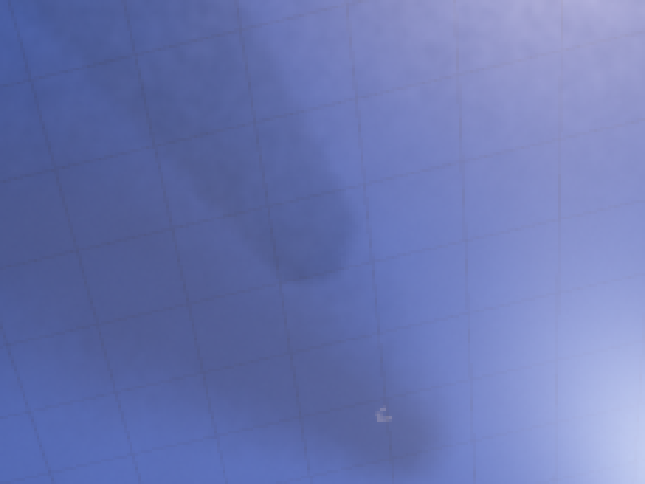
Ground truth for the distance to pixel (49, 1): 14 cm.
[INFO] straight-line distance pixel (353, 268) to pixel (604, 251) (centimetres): 3
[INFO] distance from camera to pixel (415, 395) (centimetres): 19
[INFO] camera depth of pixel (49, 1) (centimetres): 14
